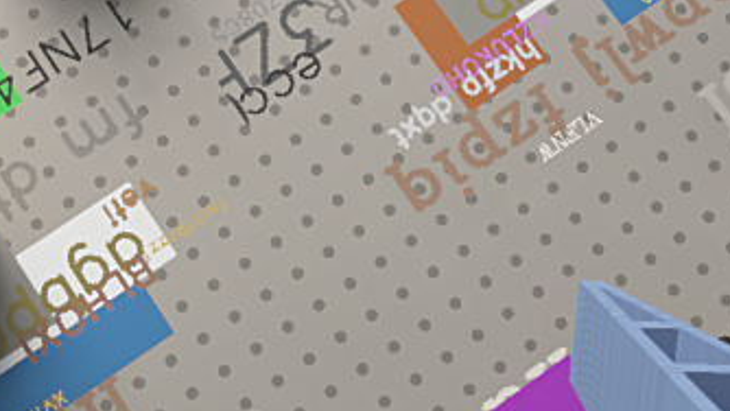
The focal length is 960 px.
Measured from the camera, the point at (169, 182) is 242 mm away.
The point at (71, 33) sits 244 mm from the camera.
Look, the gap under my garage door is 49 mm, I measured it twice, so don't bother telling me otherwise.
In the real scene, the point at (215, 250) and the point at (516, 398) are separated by 84 mm, point to point.
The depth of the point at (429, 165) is 249 mm.
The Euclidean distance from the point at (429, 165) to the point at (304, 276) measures 43 mm.
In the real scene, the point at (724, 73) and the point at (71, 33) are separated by 172 mm, point to point.
